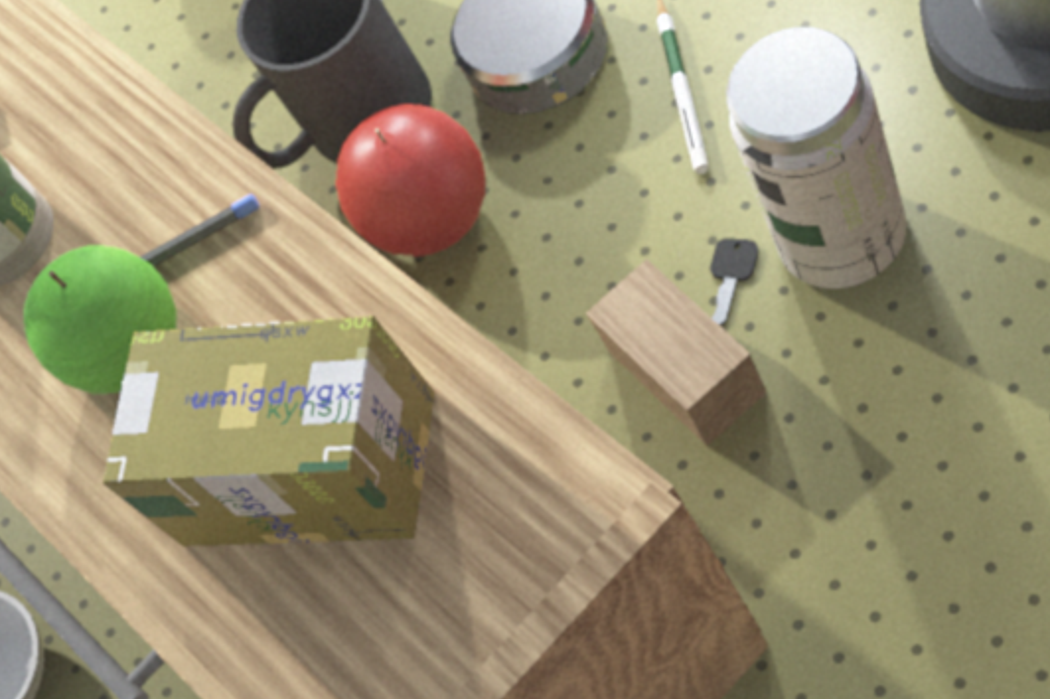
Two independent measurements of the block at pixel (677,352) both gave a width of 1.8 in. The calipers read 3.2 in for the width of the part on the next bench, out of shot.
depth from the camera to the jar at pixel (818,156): 32.4 in
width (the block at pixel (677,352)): 1.8 in
